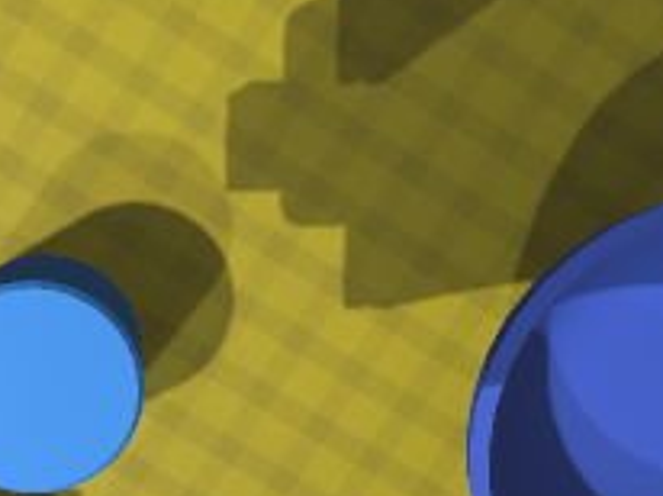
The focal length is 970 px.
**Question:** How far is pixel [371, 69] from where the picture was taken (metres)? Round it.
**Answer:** 0.17m

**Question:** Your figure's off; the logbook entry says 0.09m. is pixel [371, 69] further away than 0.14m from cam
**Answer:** nope

